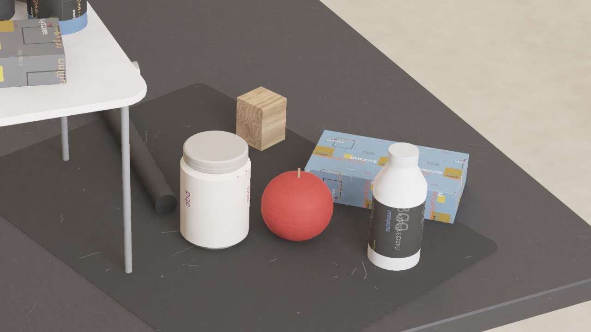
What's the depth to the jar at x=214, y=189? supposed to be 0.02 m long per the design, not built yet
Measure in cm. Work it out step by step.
Real size ~ 12.0 cm
Opposite edges: (215, 131), (215, 249)
Size in the image = 249 - 131 = 118 px
Focal length ~ 1350 px
Depth = focal length * real size / size in the image = 1350 * 12.0 / 118 = 137.3 cm
